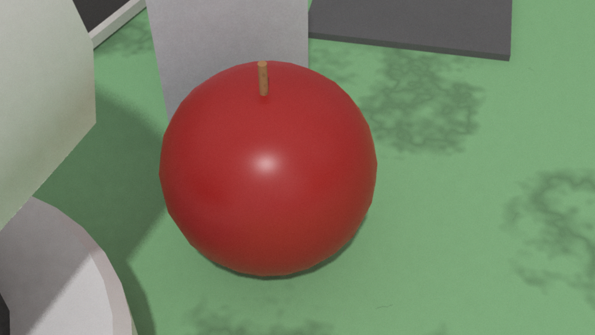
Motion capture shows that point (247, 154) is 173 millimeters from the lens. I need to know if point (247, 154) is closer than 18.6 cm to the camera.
yes
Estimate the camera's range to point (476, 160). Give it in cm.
23.6 cm
